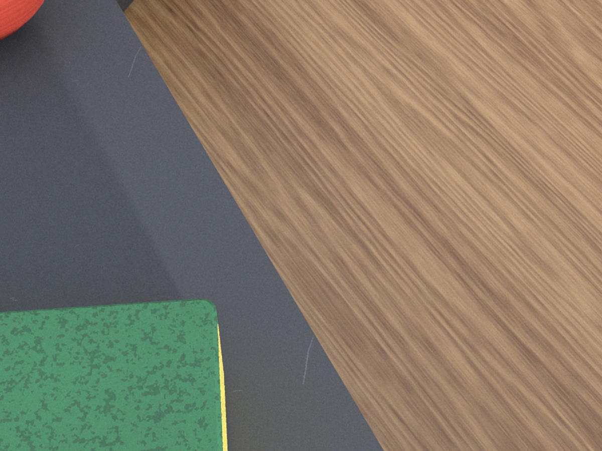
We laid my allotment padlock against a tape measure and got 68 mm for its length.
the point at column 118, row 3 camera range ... 571 mm
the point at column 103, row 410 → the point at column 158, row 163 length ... 107 mm
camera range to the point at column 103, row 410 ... 210 mm
